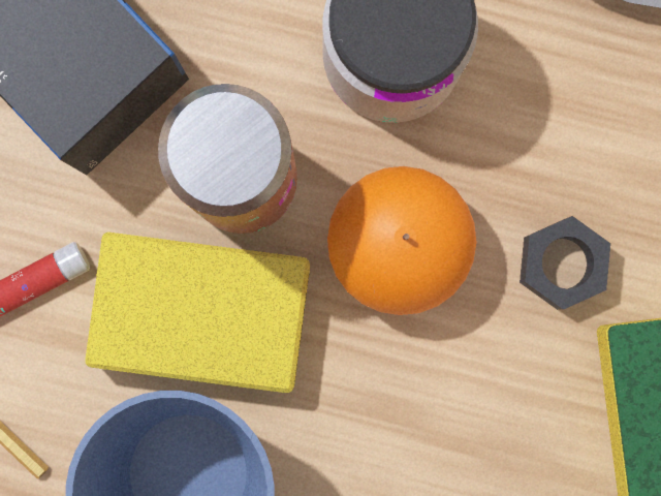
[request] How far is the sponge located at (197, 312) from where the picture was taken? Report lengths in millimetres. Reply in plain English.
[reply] The camera is 689mm from the sponge located at (197, 312).
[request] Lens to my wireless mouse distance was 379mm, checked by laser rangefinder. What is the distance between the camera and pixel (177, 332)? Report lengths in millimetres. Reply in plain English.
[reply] It's about 689mm away.
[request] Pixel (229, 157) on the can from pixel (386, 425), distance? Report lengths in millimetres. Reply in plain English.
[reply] That's roughly 189mm.
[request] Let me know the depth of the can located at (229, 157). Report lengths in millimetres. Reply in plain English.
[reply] Somewhere near 589mm.
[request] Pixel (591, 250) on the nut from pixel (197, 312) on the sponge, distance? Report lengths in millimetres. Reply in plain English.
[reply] Close to 187mm.
